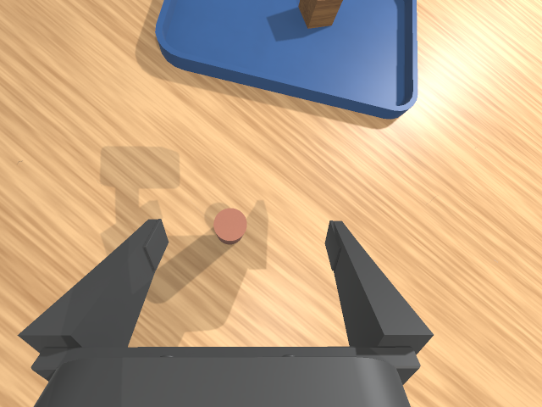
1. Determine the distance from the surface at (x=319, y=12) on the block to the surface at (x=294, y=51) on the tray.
~5.2 cm
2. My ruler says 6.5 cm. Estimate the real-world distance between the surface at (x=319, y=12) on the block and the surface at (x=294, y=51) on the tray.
6.5 cm
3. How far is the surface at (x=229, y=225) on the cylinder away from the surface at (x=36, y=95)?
~29.1 cm
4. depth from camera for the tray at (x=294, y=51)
~36.7 cm
